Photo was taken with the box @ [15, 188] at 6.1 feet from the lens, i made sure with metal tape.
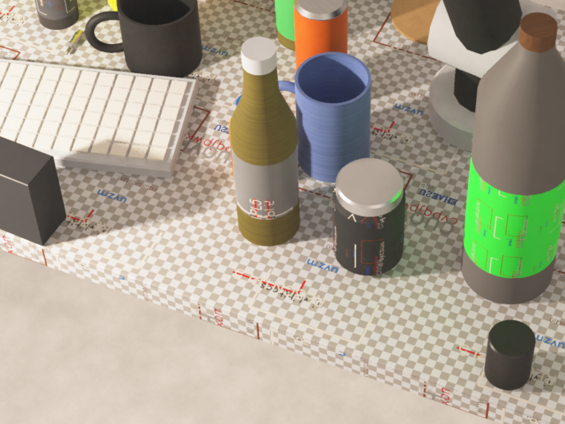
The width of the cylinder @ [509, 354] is 0.2 feet.
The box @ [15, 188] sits 6.1 feet from the camera.
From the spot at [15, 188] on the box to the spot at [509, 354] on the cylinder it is 2.2 feet.
